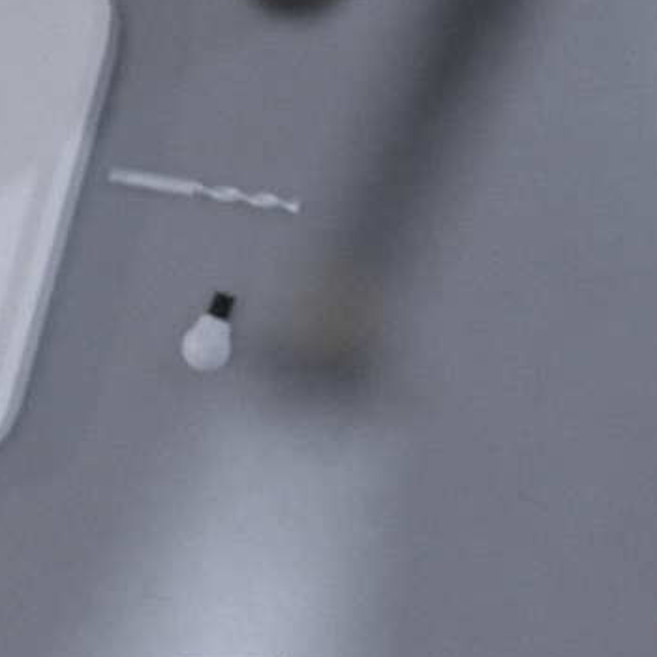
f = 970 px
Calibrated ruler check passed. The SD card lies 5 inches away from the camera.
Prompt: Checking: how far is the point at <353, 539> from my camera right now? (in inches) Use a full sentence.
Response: Measured from the camera, the point at <353, 539> is 16.7 inches away.

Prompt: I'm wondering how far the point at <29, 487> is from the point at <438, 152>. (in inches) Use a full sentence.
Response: In the real scene, the point at <438, 152> and the point at <29, 487> are separated by 9.1 inches, point to point.

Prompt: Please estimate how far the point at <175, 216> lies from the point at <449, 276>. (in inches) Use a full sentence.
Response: The 3D distance between the point at <175, 216> and the point at <449, 276> comes to 4.8 inches.

